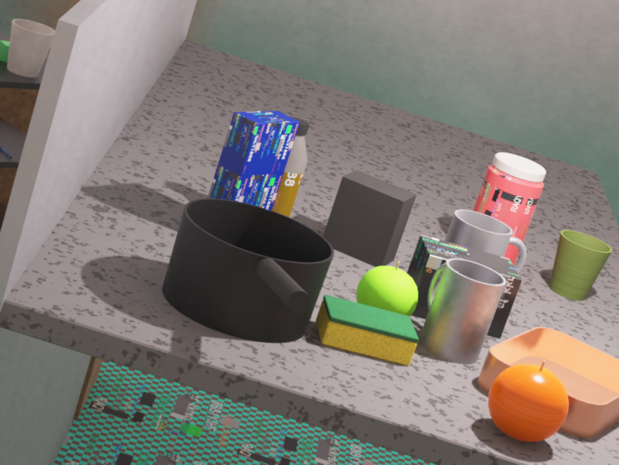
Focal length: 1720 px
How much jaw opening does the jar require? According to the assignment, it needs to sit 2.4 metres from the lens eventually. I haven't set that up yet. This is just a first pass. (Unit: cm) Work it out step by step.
Distance ≈ 233.6 cm
Edge pixels: (482, 184), (536, 204)
Size in pixels = √((536 − 482)² + (204 − 184)²) = 58 px
Actual size = distance × size in pixels / focal length = 233.6 × 58 / 1720 = 7.9 cm
